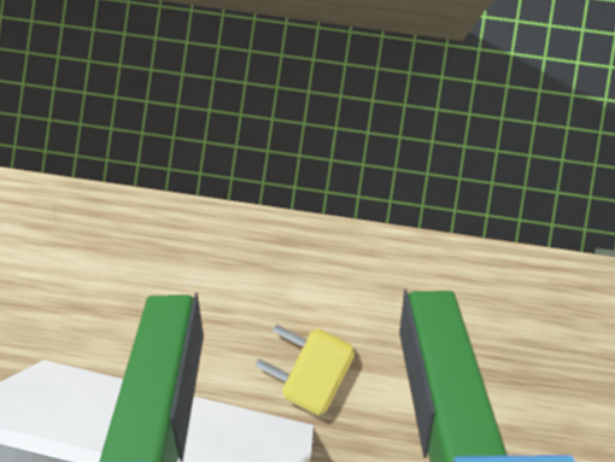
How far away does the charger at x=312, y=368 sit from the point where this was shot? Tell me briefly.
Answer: It's 288 mm away.
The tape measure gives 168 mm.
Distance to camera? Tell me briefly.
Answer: Using the given value, 168 mm.
